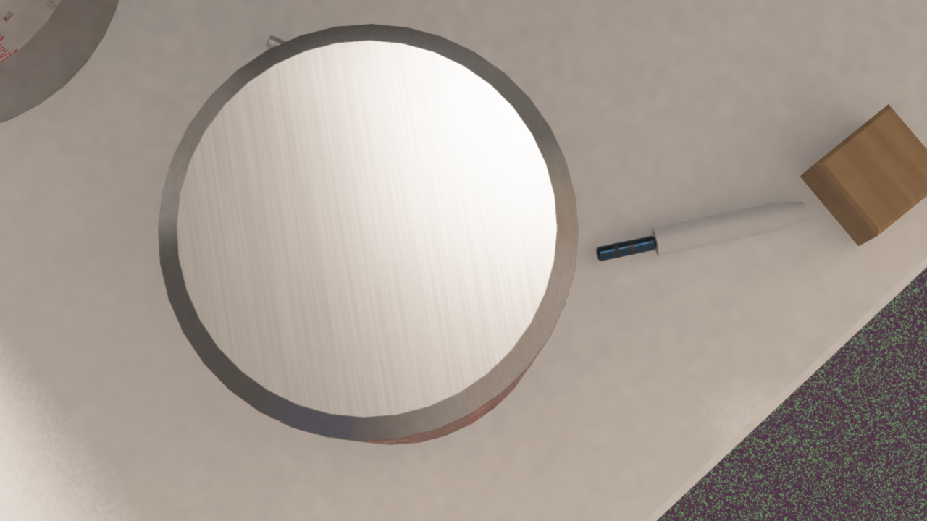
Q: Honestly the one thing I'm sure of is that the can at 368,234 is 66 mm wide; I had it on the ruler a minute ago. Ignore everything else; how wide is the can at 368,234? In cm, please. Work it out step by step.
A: Actual size = 6.6 cm (from the question)
No estimate is needed, so the answer is 6.6 cm.
